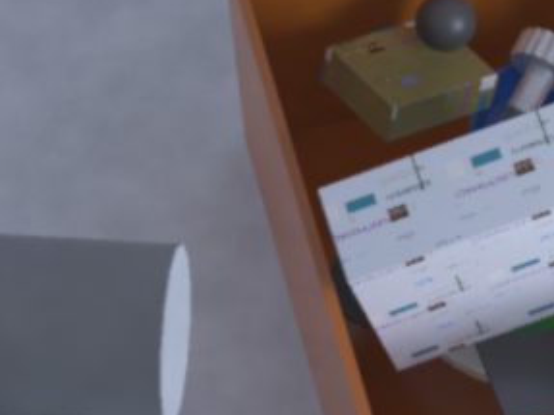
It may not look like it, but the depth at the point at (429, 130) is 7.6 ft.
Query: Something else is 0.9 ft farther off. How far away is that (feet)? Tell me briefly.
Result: Going by the figure you gave, it's 8.5 ft.
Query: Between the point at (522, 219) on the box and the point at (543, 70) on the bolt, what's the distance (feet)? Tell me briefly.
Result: It comes to 1 ft.
